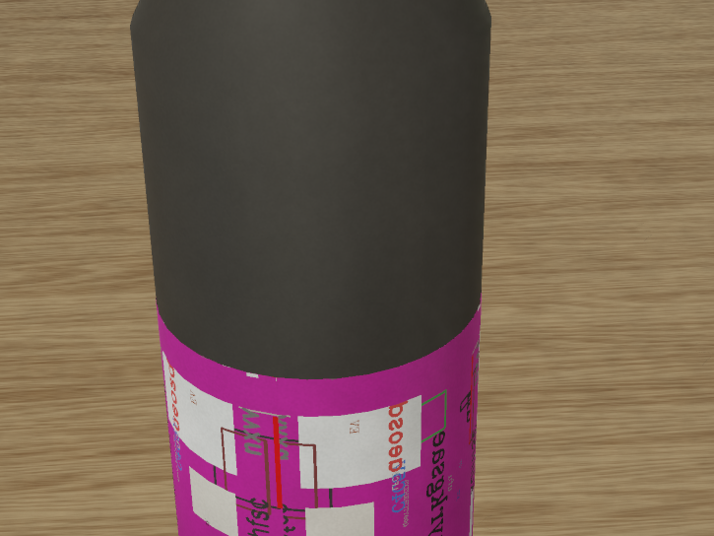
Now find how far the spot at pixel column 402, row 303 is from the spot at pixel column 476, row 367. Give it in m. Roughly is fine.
approximately 0.05 metres
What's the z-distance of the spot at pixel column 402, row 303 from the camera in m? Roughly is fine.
approximately 0.36 metres
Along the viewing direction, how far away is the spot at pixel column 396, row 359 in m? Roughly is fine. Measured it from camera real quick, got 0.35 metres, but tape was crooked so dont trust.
approximately 0.36 metres
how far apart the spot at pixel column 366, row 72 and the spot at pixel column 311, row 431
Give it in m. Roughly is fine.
approximately 0.1 metres
